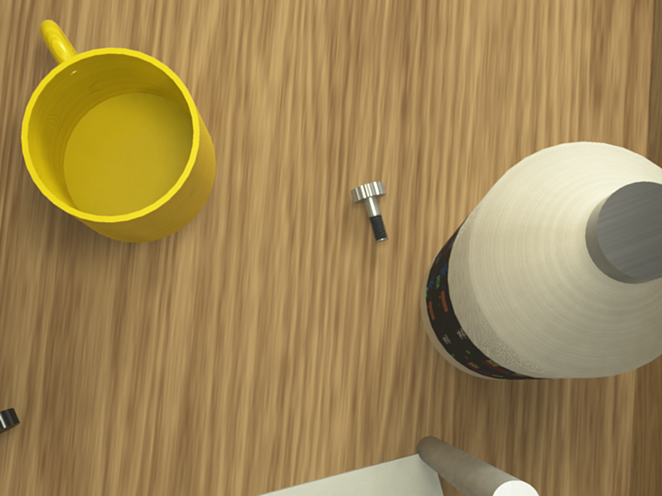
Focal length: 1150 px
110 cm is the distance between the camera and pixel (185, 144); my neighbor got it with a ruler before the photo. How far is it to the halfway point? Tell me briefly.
That would be 55 cm.
